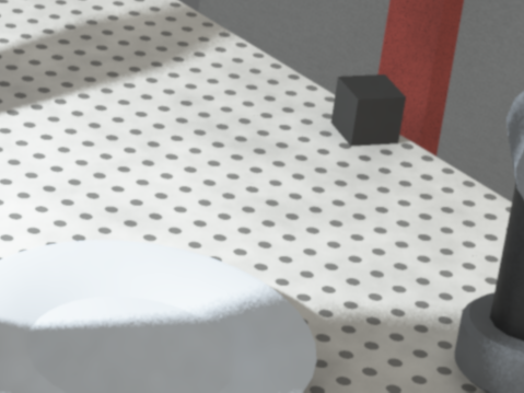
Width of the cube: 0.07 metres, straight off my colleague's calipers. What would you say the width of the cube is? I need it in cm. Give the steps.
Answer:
True span = 7.0 cm (given)
So the width is 7.0 cm.
